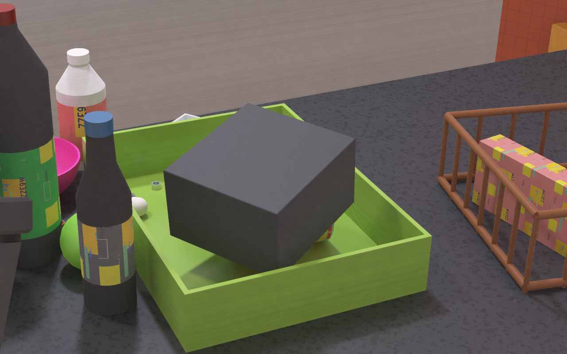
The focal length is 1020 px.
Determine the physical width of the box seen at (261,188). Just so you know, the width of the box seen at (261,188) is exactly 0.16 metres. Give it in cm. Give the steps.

Physical span ≈ 16.0 cm (your figure)
No estimate is needed, so the answer is 16.0 cm.
